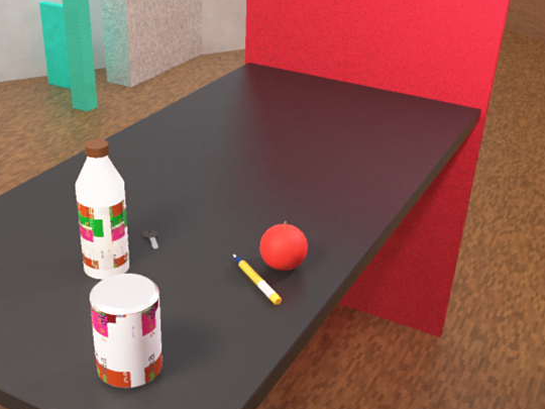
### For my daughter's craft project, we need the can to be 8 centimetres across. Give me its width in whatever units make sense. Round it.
About 7 centimetres

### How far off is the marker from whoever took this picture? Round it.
About 100 centimetres

